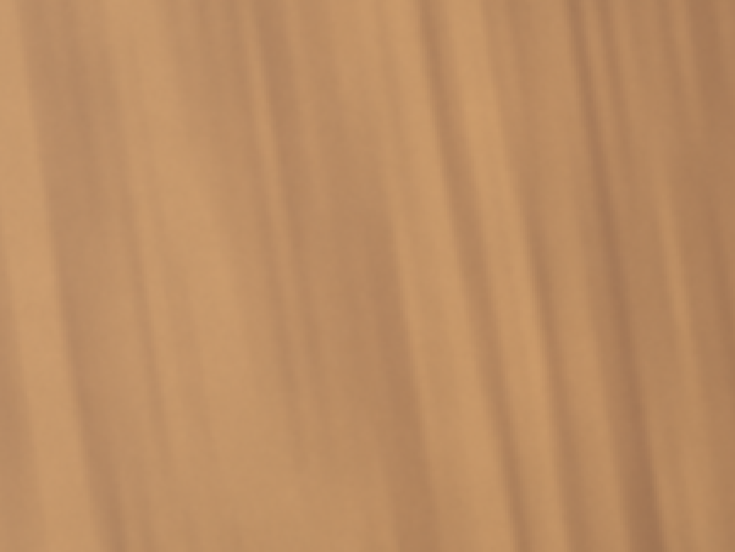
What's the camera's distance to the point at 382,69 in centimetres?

15 cm.

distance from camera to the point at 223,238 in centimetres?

15.2 cm.

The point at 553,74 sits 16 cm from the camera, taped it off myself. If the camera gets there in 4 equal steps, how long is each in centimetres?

4 cm.

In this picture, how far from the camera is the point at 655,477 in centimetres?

15.9 cm.

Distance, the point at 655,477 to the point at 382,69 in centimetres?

6.3 cm.

